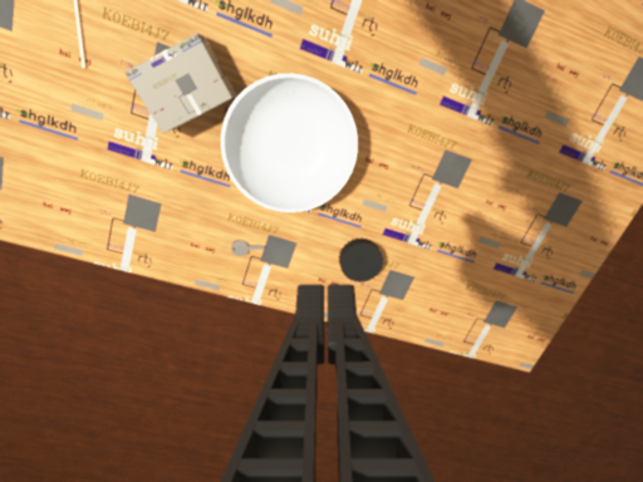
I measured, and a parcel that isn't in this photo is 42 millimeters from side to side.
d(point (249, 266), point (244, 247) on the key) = 27 millimeters.
